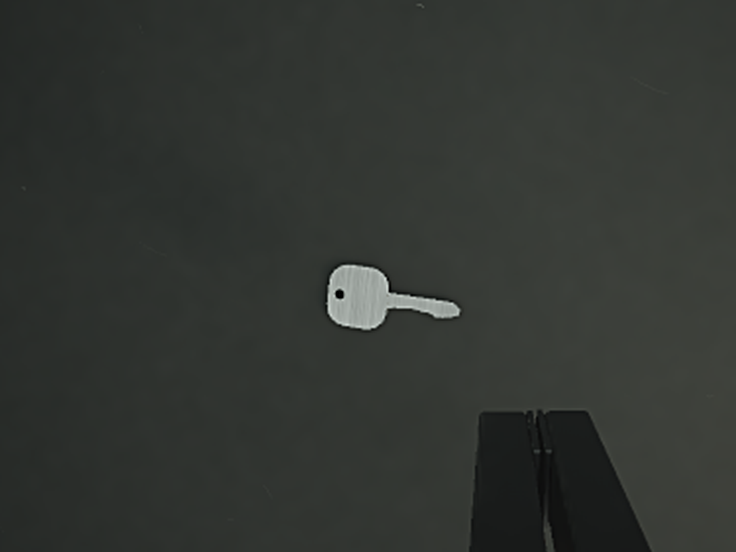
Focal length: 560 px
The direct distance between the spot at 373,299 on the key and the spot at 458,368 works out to 4.2 centimetres.
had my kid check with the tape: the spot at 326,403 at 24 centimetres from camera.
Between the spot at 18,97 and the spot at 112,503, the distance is 23.3 centimetres.
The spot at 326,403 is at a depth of 24 centimetres.
